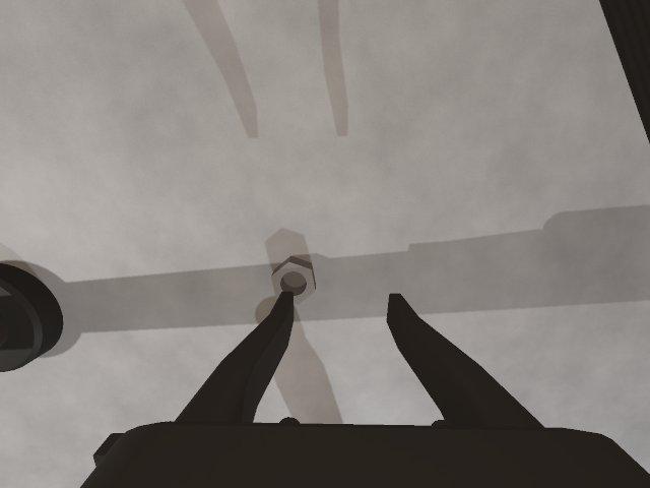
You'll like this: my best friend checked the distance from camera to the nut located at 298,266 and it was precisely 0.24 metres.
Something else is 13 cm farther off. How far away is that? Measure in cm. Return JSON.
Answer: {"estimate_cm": 37}
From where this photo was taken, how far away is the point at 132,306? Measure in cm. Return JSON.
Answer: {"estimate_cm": 26.7}
